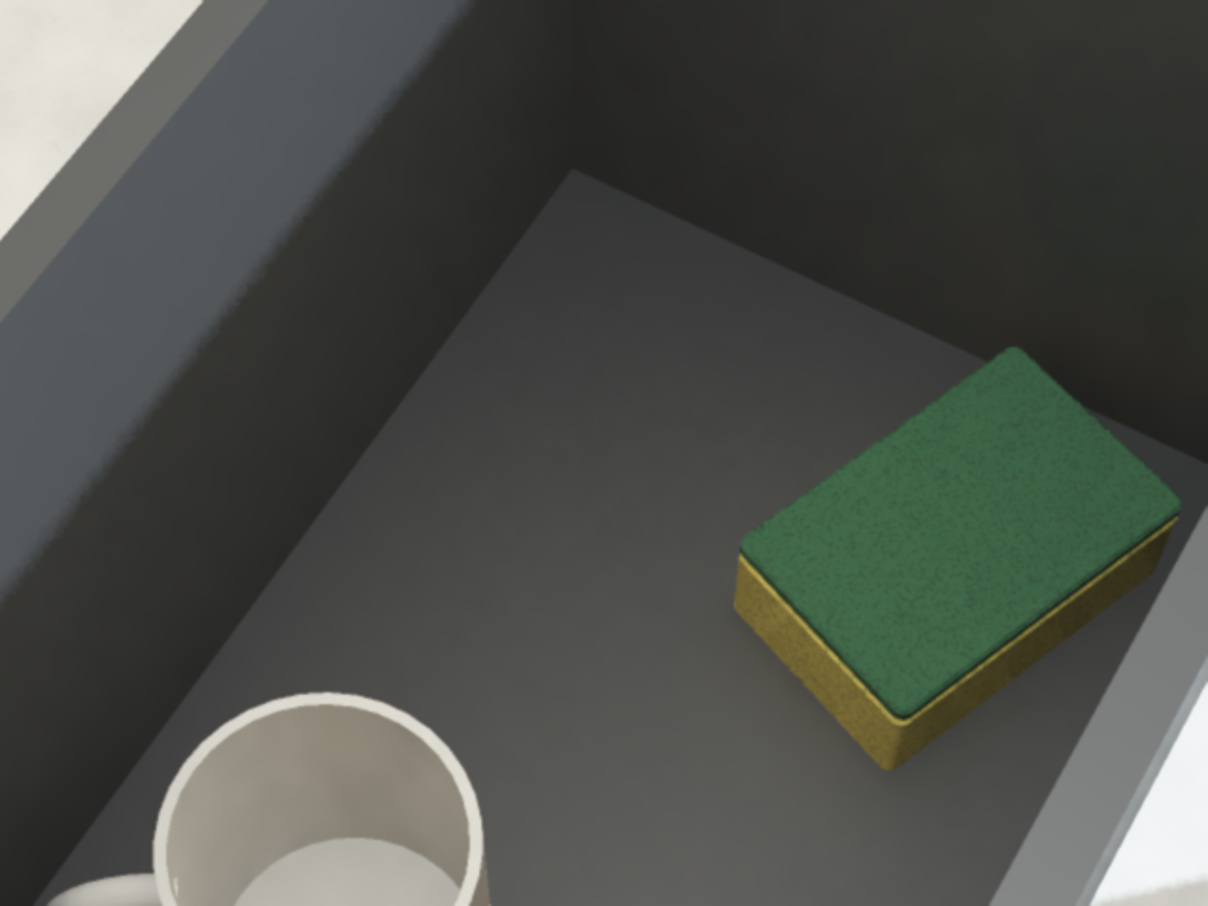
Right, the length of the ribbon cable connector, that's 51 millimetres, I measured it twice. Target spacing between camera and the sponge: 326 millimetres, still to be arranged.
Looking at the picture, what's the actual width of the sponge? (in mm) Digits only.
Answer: 75
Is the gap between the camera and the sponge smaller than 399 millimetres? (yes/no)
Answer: no
